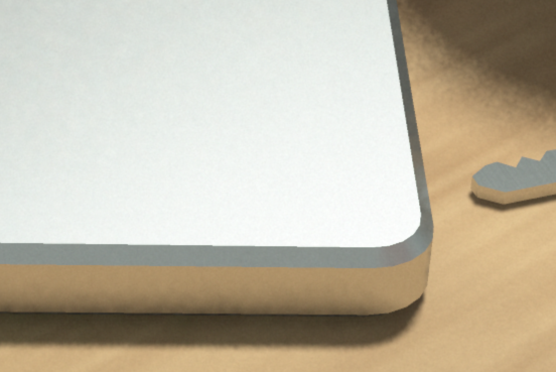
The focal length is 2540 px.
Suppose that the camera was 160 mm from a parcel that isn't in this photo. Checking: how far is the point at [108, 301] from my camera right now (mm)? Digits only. 338
